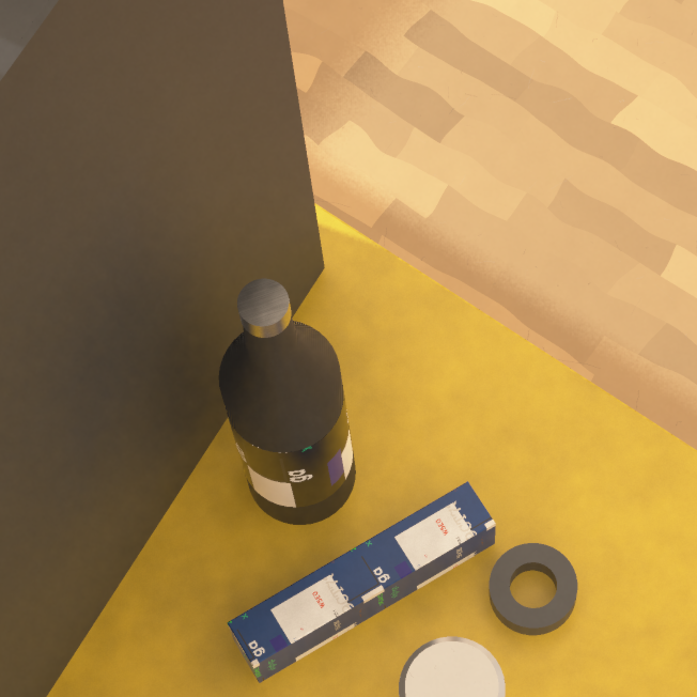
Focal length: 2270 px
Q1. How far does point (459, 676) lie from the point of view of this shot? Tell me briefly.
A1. The distance between the lens and point (459, 676) is 1.4 metres.

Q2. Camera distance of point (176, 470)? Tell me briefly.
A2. Point (176, 470) sits 1.55 metres from the camera.

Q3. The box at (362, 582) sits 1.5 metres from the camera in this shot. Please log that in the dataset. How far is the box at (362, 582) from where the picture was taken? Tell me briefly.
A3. The box at (362, 582) is at a depth of 1.5 metres.

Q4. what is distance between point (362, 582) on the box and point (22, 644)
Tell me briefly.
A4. Taking depth into account, point (362, 582) on the box and point (22, 644) are 0.23 metres apart.

